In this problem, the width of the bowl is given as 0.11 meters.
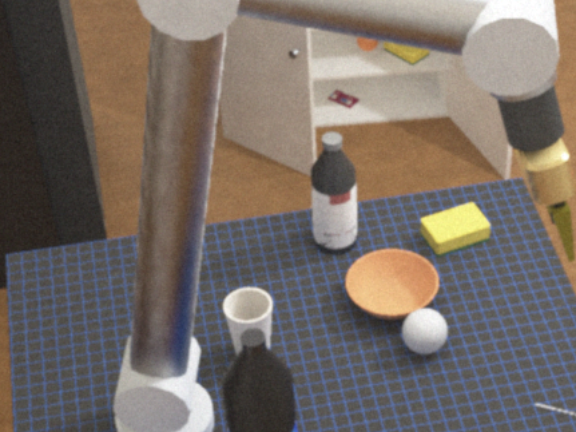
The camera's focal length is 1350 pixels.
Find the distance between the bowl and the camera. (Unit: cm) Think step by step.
True size ~ 11.0 cm, as given
Opposite edges: (346, 284), (437, 284)
Size in the image = 437 - 346 = 91 px
Distance = focal length * true size / size in the image = 1350 * 11.0 / 91 = 163.2 cm
